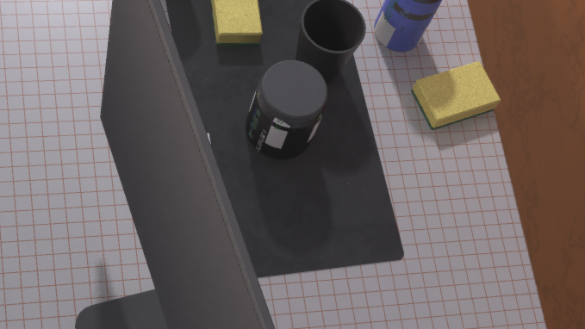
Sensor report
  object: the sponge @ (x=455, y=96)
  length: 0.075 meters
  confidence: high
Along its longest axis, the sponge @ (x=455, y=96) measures 0.075 meters.
